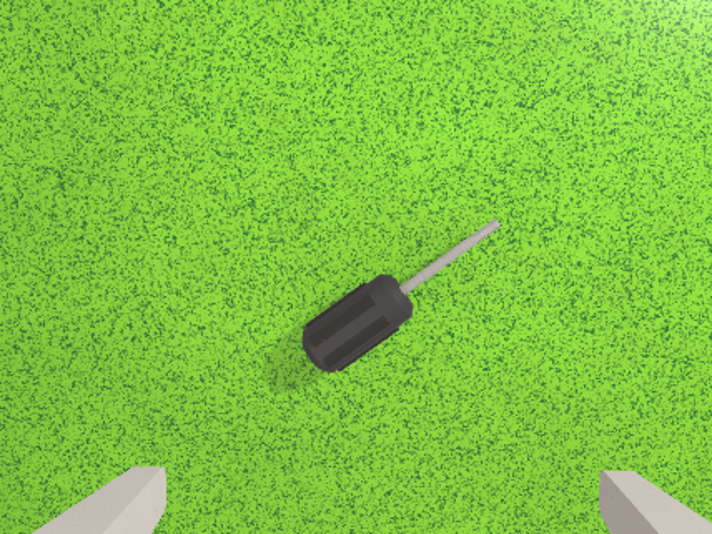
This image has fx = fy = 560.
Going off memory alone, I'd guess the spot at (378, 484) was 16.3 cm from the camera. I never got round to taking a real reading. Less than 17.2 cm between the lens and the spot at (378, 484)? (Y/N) N
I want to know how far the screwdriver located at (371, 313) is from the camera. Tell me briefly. It's about 21.4 cm away.
